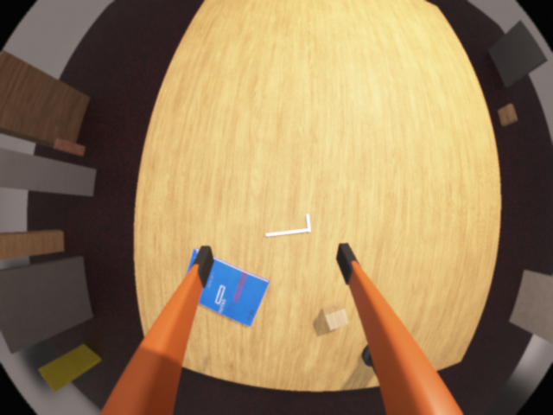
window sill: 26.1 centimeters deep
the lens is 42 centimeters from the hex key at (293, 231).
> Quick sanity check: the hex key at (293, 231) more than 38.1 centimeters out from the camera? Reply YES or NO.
YES
